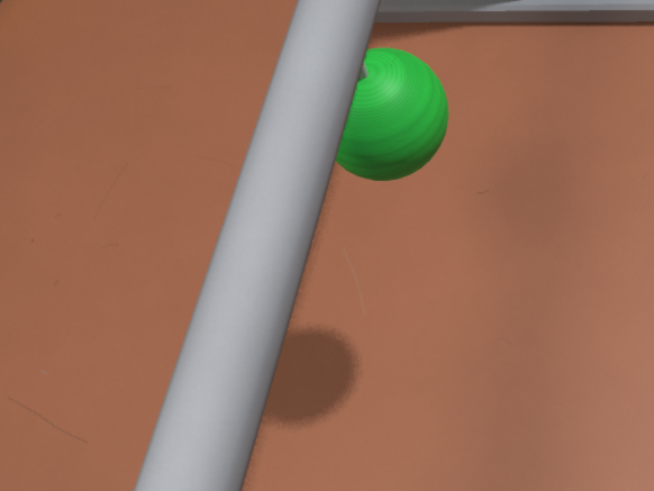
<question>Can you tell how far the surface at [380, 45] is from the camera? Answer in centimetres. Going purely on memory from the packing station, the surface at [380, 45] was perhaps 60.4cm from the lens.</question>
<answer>49.7 centimetres.</answer>
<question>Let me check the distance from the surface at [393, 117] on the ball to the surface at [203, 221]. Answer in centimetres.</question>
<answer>22 centimetres.</answer>
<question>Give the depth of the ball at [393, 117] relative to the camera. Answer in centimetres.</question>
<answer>26.8 centimetres.</answer>
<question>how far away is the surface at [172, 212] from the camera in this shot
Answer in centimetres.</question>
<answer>48 centimetres.</answer>
